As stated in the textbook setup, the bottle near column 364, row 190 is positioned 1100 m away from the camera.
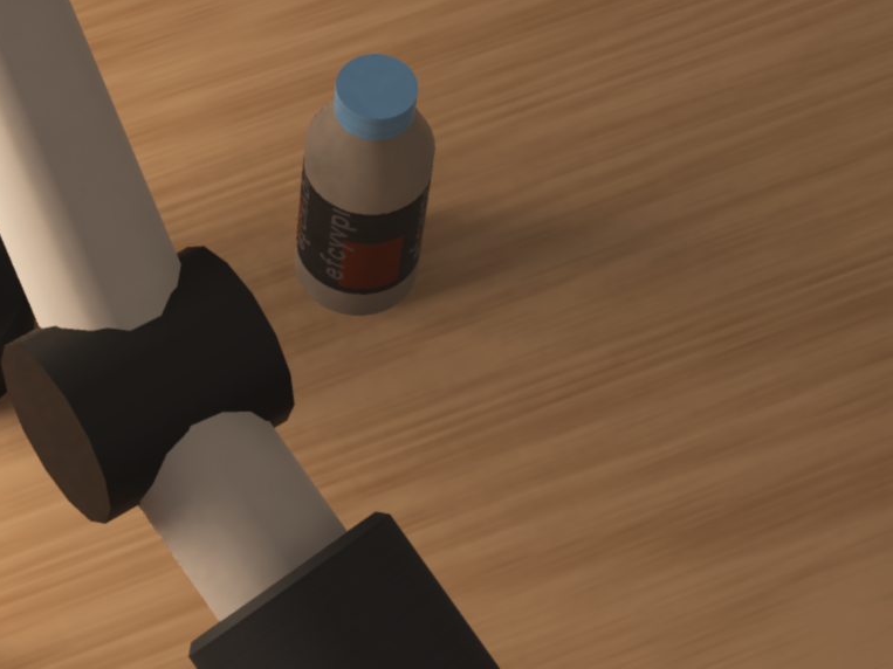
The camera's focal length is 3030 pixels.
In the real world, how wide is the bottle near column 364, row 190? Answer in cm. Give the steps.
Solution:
1100 m can't be right, so I'll go by the picture.
Distance ≈ 112.9 cm
Edge pixels: (302, 176), (428, 193)
Span in the image = √((428 − 302)² + (193 − 176)²) = 127 px
Physical span = distance × span in the image ÷ focal length = 112.9 × 127 ÷ 3030 = 4.7 cm
